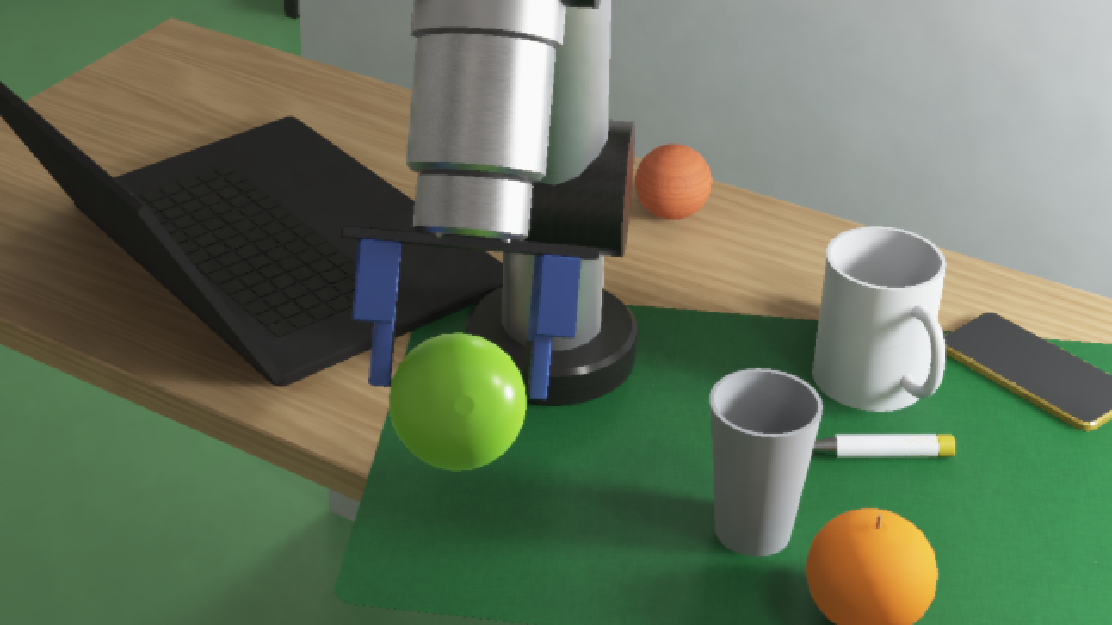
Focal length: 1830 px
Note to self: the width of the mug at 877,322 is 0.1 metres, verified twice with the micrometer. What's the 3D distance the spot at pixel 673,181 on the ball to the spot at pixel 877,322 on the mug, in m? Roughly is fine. ~0.3 metres
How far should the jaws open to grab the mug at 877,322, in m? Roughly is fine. 0.1 metres
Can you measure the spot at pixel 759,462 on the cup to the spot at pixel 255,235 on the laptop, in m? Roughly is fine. ~0.6 metres
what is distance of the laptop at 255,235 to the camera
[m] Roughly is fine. ~1.8 metres
